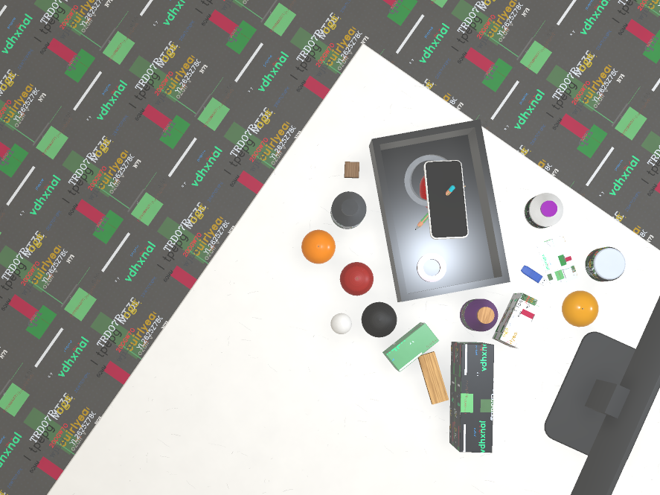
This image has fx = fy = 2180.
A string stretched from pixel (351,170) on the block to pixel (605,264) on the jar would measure 0.5 m.
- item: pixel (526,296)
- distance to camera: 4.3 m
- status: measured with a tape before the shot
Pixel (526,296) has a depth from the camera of 4.3 m.
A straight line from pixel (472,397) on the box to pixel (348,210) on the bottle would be 0.4 m long.
